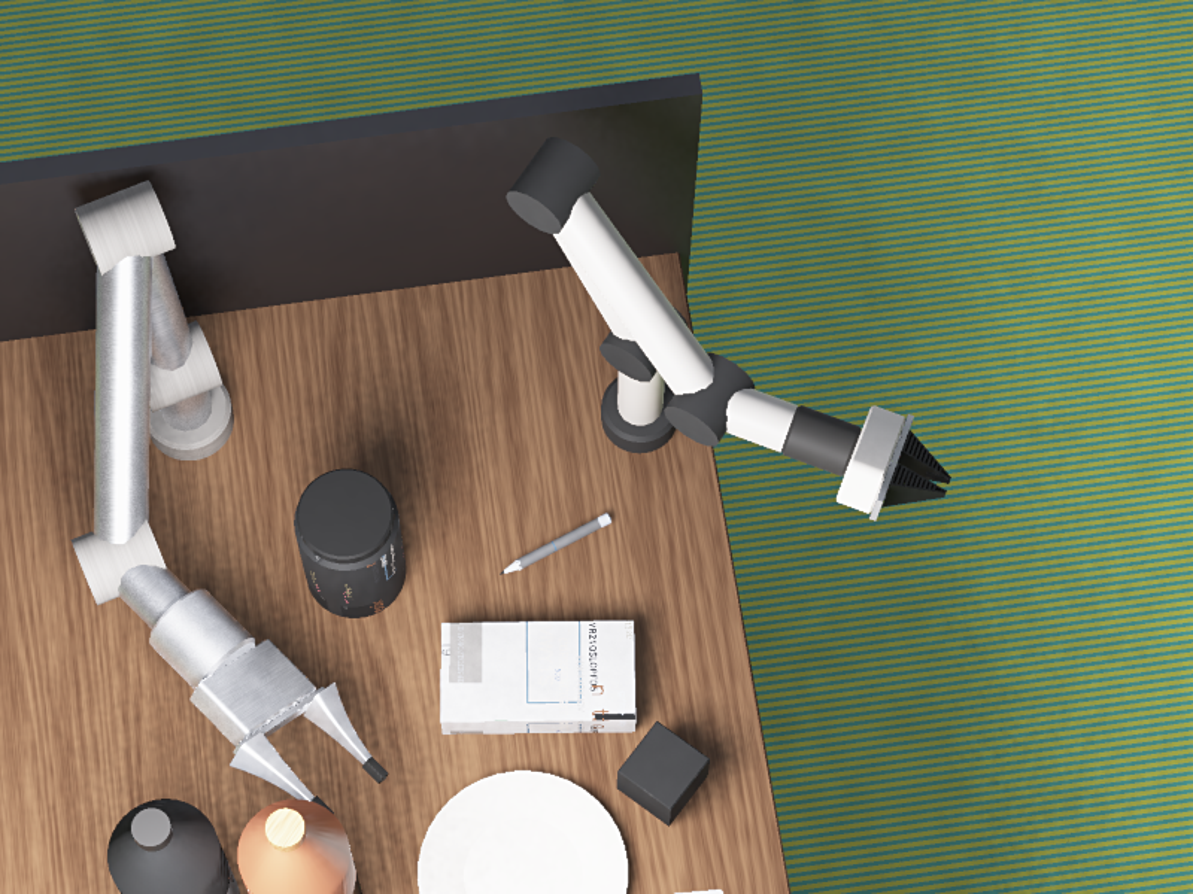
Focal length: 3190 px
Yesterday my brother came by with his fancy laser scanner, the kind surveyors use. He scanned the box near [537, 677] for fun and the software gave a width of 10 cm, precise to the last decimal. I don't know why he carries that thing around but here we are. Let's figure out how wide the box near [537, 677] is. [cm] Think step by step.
Real span ≈ 10.0 cm (given)
Answer: 10.0 cm
